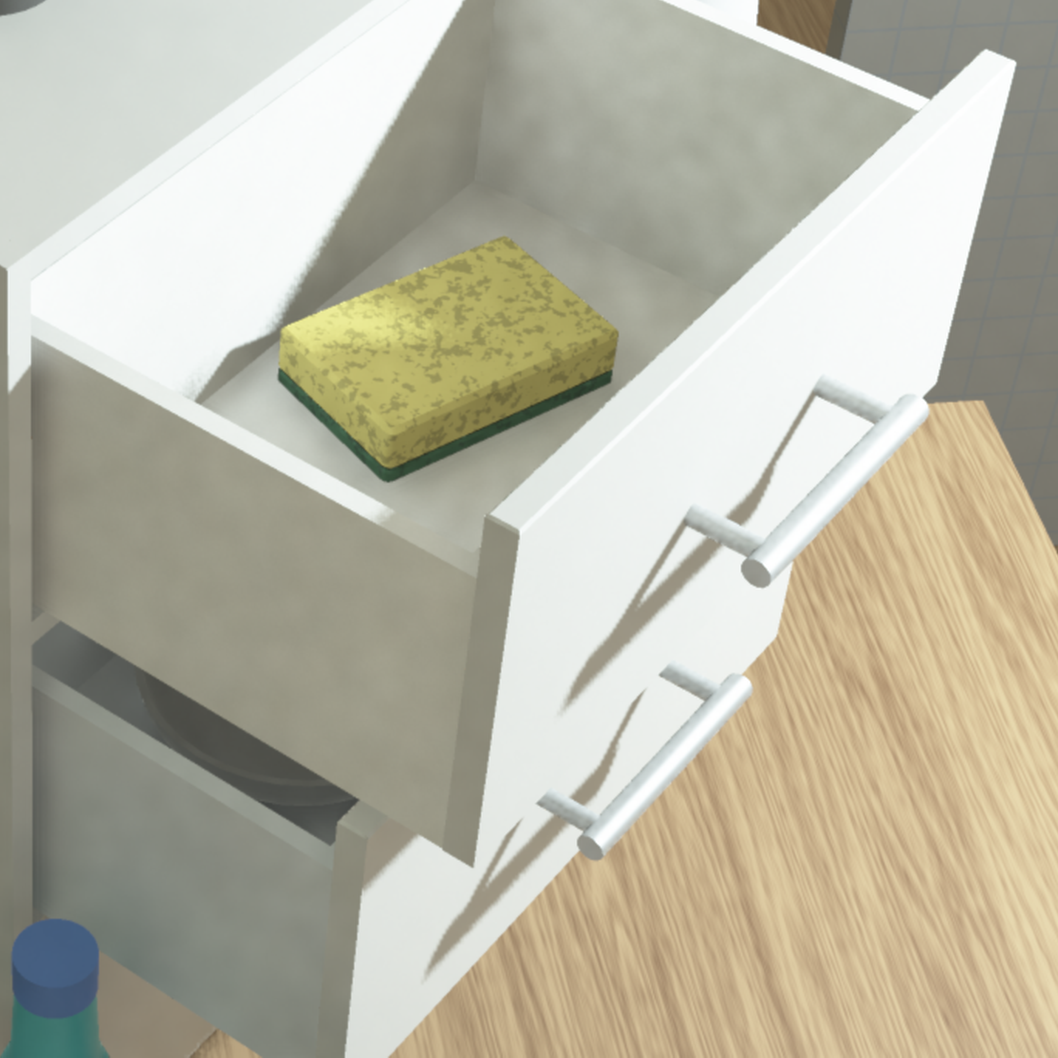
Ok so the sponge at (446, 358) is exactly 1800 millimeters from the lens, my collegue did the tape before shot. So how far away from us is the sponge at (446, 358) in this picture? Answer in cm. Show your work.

Distance from the camera = 180.0 cm (your figure)
Answer: 180.0 cm
